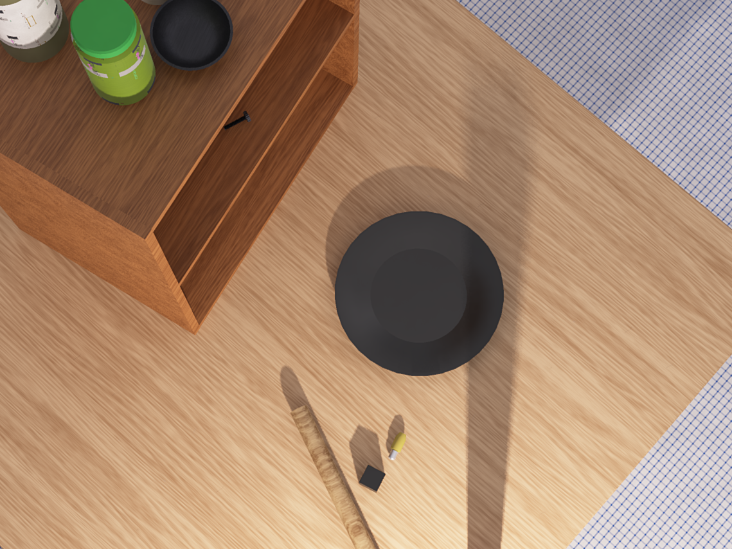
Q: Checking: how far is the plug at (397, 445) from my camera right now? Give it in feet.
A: The camera is 7 ft from the plug at (397, 445).
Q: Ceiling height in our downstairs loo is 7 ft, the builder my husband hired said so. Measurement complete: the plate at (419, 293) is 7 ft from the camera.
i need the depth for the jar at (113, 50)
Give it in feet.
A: 5 ft from the camera.
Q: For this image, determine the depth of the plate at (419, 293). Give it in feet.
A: According to the information above, 7 ft.
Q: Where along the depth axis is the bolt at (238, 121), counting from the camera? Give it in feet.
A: 6 ft from the camera.
